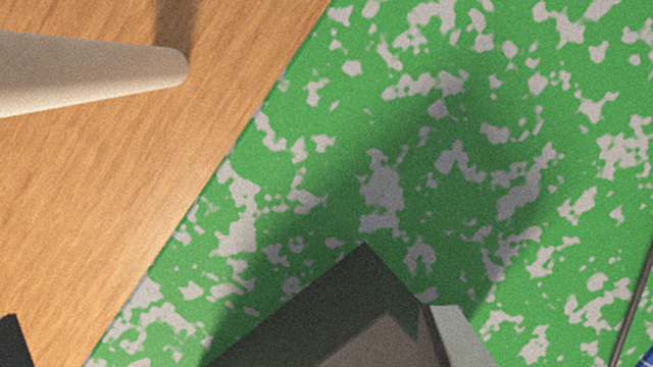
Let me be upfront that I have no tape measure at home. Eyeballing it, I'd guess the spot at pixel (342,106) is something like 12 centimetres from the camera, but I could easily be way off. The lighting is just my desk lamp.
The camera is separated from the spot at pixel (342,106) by 17.1 centimetres.
